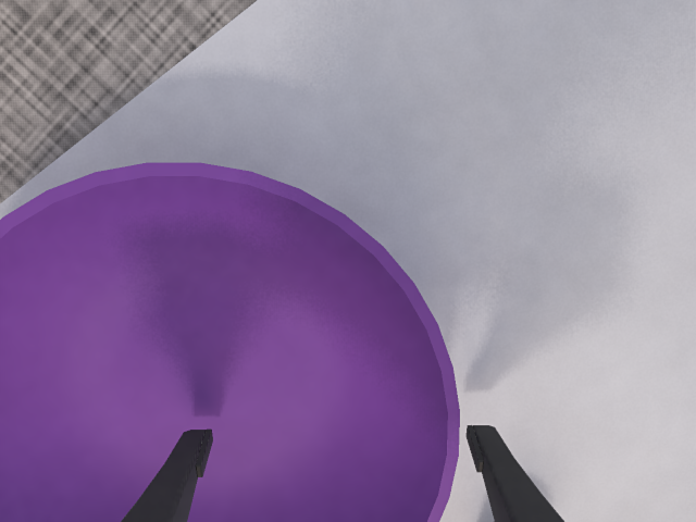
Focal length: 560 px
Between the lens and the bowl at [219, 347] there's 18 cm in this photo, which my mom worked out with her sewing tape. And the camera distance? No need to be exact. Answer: 18 cm
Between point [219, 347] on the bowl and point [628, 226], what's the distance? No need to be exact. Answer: 14 cm
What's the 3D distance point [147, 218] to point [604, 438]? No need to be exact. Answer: 17 cm
